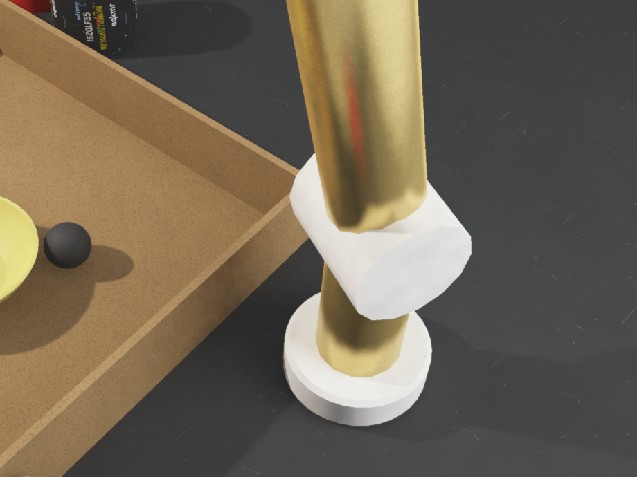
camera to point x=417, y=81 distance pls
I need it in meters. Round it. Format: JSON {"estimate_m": 0.56}
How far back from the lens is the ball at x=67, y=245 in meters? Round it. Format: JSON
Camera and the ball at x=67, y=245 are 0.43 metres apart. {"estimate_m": 0.43}
